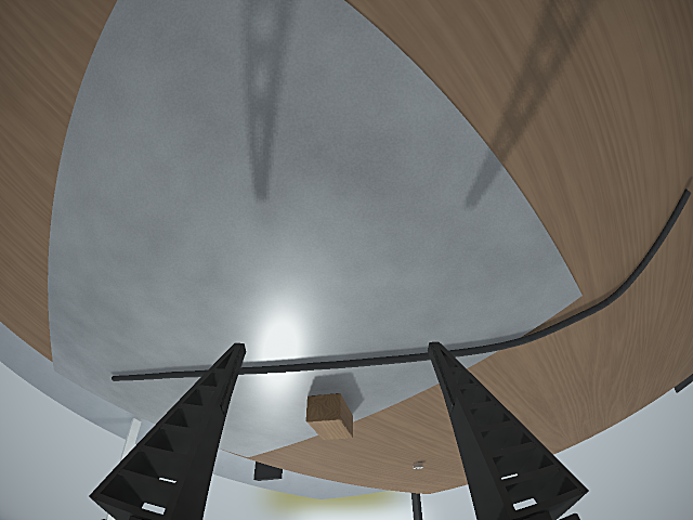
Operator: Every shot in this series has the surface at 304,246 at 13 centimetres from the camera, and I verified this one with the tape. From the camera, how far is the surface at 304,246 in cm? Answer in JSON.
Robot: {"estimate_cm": 13}
